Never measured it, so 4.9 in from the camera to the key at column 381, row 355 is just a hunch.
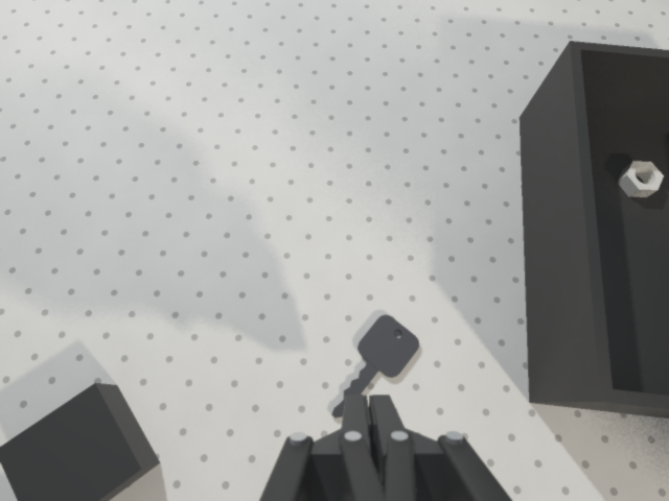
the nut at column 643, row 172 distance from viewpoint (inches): 9.1
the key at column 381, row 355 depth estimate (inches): 8
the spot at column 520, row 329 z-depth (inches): 8.3
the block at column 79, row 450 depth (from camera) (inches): 6.8
